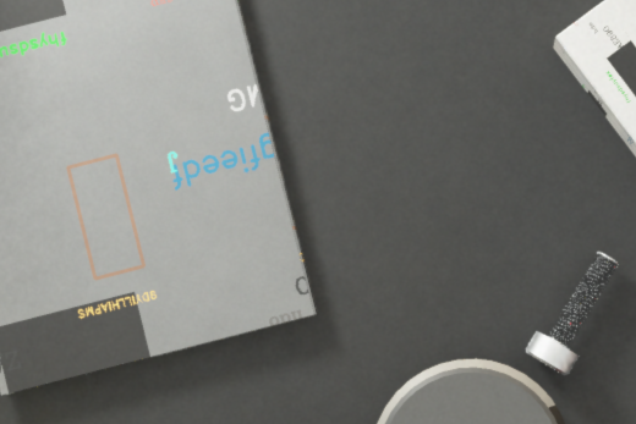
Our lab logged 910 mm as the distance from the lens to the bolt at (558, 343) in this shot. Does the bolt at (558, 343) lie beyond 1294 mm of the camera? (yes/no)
No

